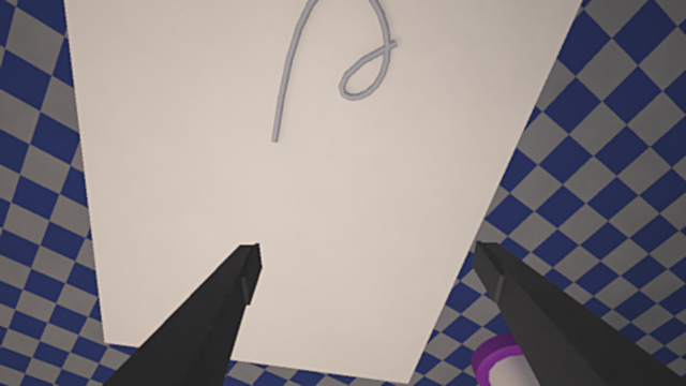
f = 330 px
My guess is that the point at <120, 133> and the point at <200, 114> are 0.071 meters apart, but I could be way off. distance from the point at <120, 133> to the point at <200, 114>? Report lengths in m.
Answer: Approximately 0.075 meters
